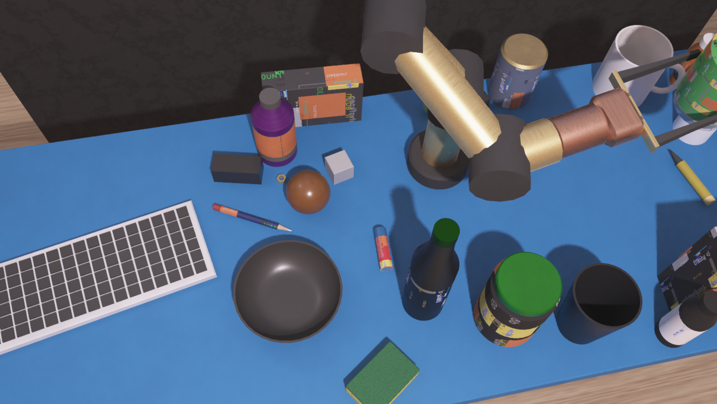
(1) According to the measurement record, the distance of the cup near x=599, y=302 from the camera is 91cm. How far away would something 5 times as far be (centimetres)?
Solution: Going by the figure you gave, it's 455 centimetres.
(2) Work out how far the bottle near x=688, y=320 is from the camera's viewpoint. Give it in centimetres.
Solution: 84.2 centimetres.
